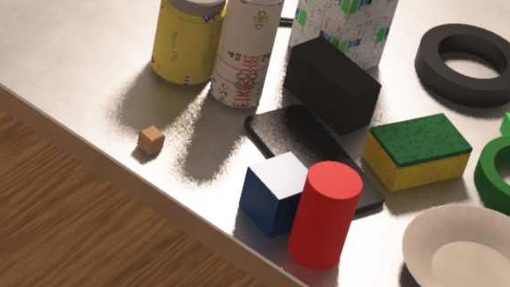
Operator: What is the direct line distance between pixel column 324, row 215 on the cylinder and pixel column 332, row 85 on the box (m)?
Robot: 0.21 meters
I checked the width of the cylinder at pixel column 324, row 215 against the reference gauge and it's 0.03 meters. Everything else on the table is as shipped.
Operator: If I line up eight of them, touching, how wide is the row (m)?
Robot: 0.24 meters
